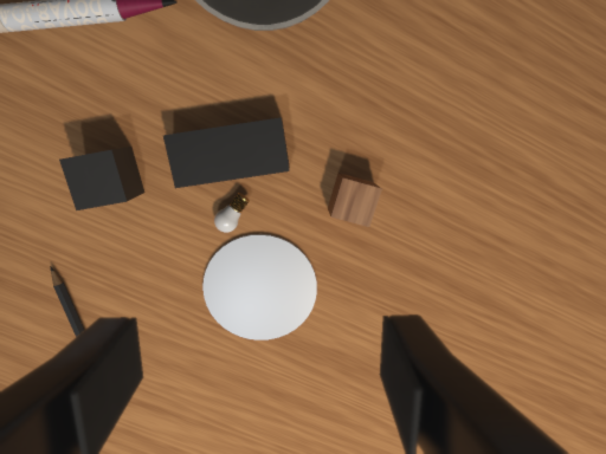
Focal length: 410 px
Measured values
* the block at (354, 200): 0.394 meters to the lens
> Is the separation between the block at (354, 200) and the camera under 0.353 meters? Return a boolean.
False
